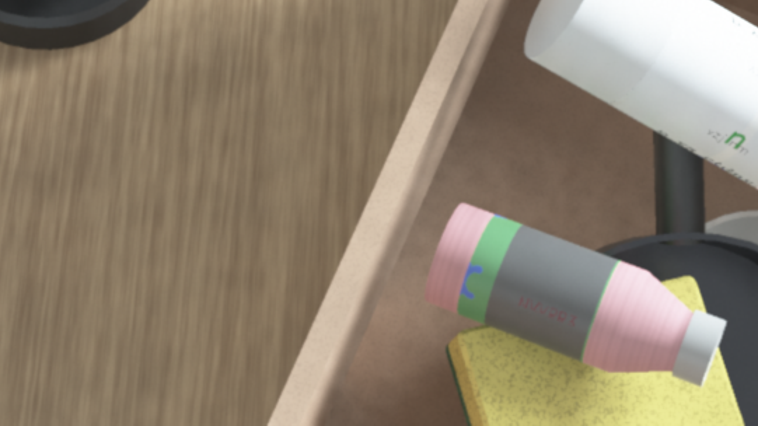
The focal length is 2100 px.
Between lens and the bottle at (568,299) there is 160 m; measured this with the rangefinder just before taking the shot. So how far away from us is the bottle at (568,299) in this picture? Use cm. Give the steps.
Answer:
160 m can't be right, so I'll go by the picture.
True span ~ 12.1 cm
Opposite edges: (438, 250), (713, 353)
Apparent span = sqrt((713 - 438)**2 + (353 - 250)**2) = 294 px
Depth = focal length * true span / apparent span = 2100 * 12.1 / 294 = 86.4 cm
